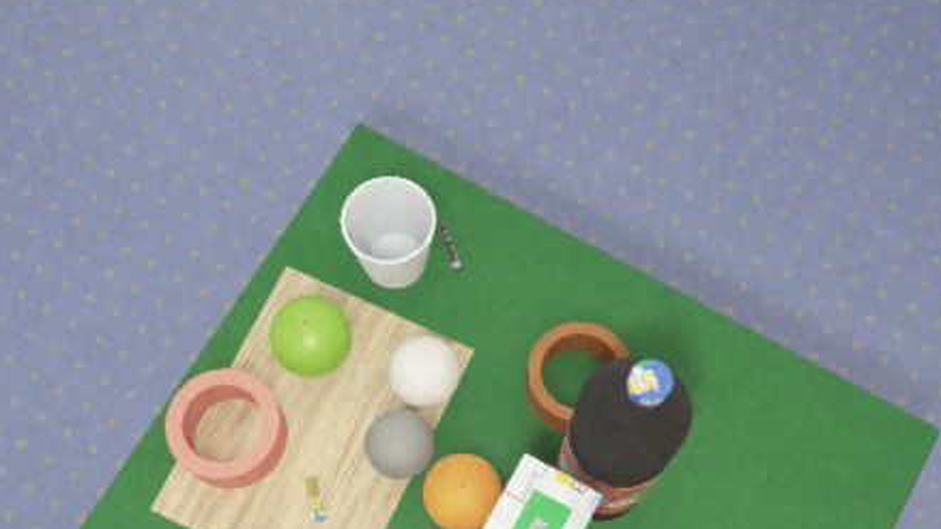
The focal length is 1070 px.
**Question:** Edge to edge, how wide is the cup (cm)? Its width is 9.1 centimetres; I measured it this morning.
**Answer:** 9.1 centimetres

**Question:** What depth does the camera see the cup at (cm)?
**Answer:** 109.9 centimetres

